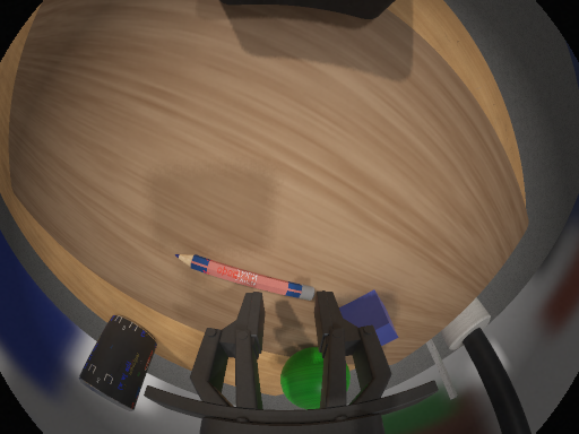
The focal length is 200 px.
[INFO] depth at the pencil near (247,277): 12.7 cm
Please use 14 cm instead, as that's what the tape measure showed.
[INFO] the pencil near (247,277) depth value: 14 cm
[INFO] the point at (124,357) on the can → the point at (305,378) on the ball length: 21.5 cm
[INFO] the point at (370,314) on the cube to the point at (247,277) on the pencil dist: 10.4 cm
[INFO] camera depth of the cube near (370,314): 14.6 cm
